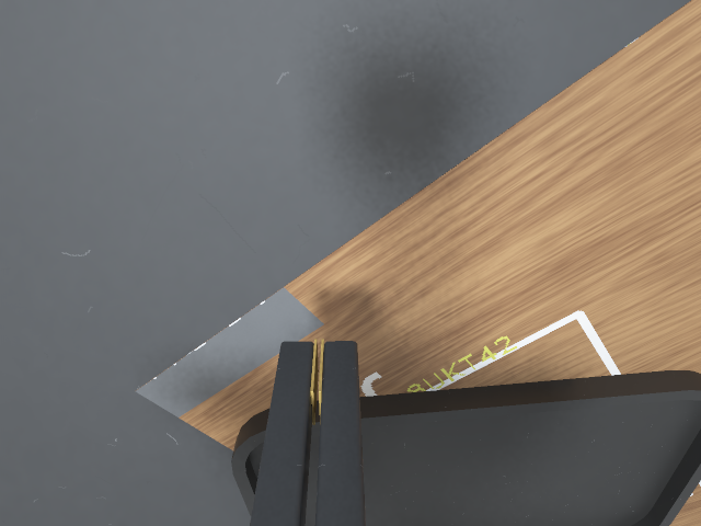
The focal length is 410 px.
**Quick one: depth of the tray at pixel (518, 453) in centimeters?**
20cm

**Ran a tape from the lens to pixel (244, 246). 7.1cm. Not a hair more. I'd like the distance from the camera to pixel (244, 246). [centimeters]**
7.1cm

